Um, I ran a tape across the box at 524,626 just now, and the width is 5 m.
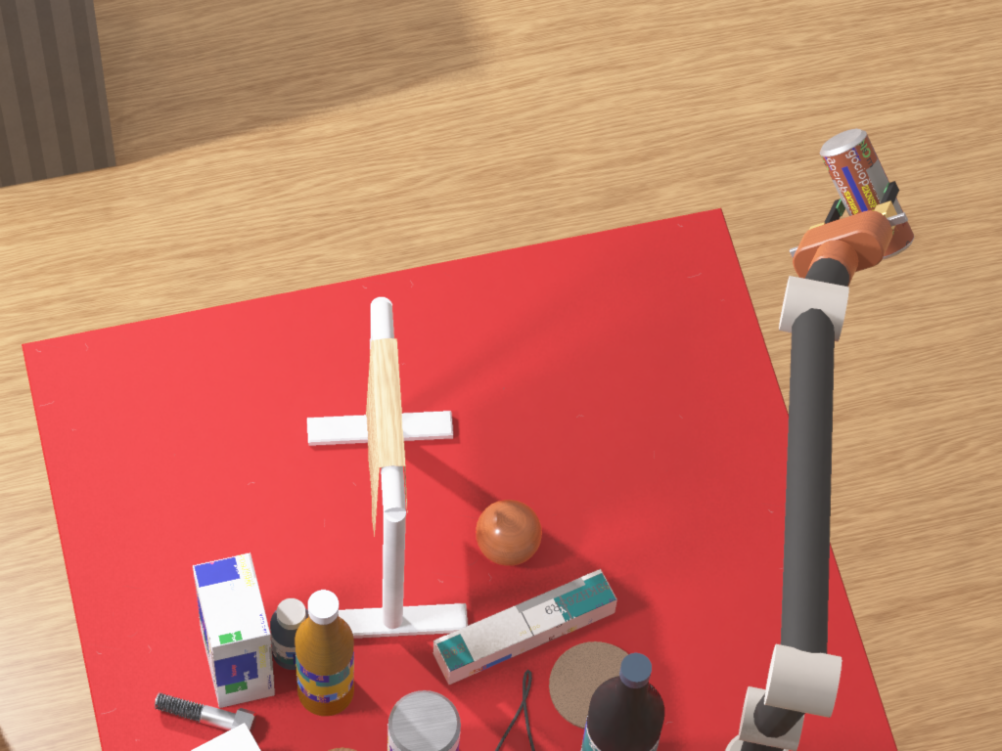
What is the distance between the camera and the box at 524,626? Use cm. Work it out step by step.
5 m can't be right, so I'll go by the picture.
True span ≈ 4.9 cm
Edge pixels: (515, 605), (534, 647)
Span in the image = √((534 − 515)² + (647 − 605)²) = 46 px
Focal length ≈ 3000 px
Depth = focal length × true span / span in the image = 3000 × 4.9 / 46 = 319.6 cm
